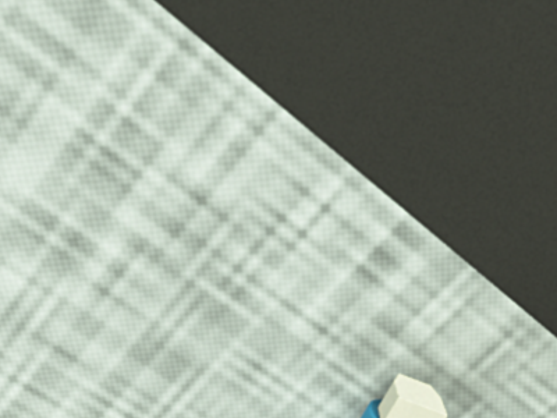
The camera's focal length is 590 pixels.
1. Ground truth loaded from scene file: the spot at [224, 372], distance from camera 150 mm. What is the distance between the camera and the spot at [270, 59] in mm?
Roughly 125 mm.
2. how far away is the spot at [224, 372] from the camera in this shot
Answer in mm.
150 mm.
